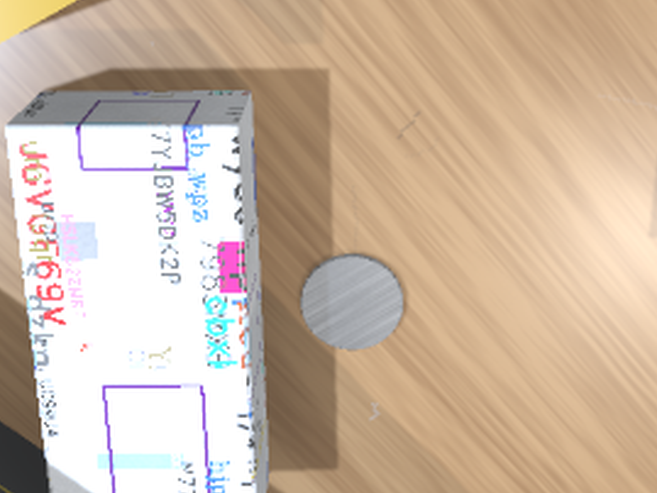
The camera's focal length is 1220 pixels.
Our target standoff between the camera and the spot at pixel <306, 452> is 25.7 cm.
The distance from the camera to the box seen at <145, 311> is 25.5 cm.
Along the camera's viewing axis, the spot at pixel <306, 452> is 29.9 cm out.
